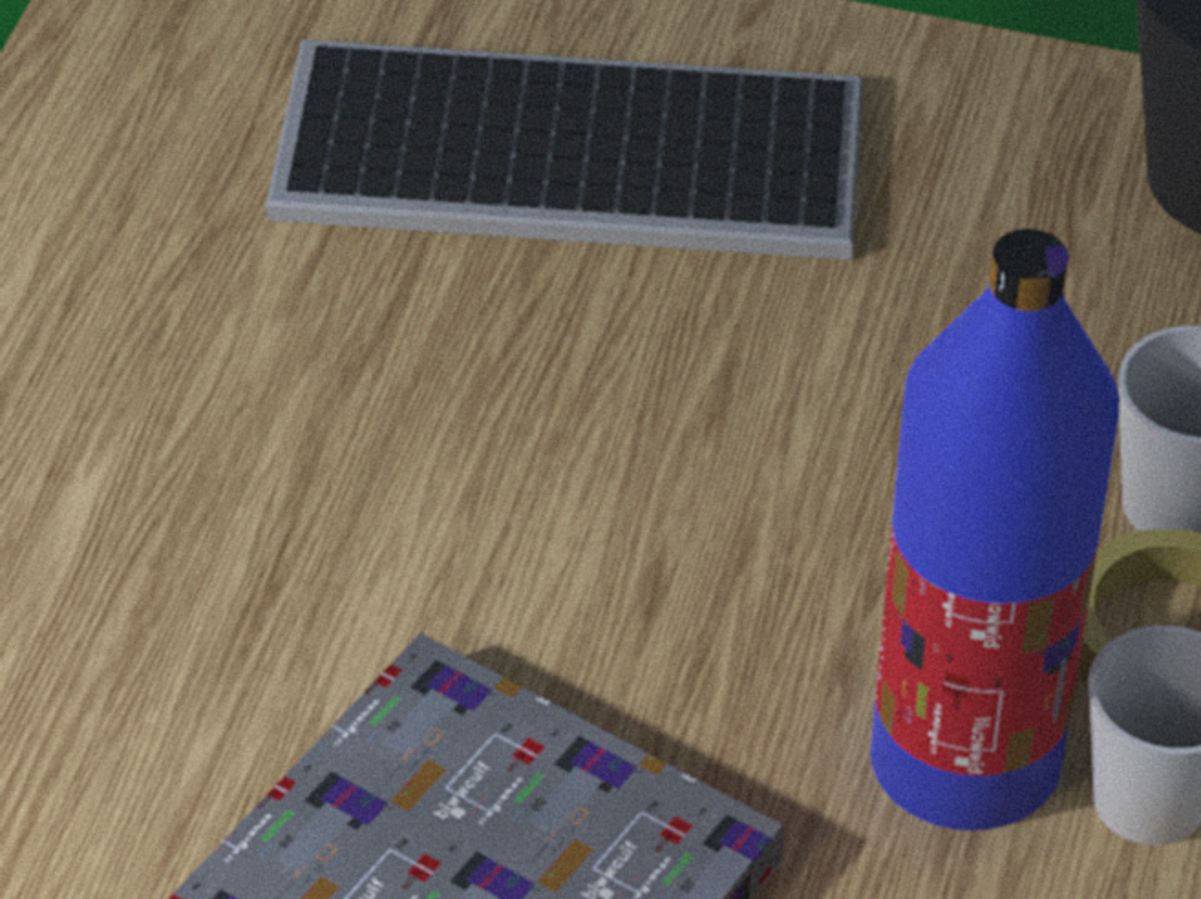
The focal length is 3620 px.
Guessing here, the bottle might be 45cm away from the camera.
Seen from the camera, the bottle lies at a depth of 148cm.
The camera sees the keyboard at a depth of 188cm.
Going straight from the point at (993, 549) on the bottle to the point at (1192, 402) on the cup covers 30cm.
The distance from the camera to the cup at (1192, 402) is 174cm.
